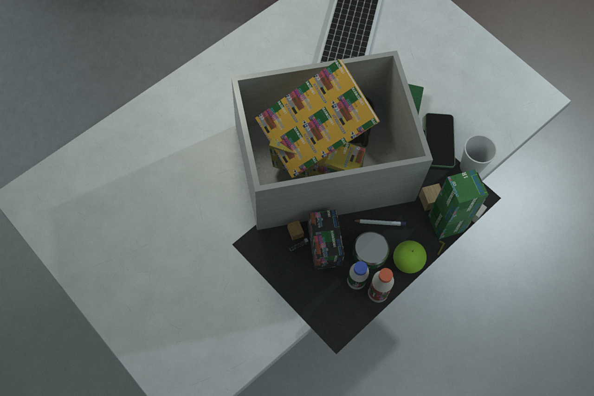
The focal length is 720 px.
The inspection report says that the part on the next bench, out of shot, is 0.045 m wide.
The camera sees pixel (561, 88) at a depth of 2.8 m.
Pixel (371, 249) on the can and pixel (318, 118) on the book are 0.3 m apart.
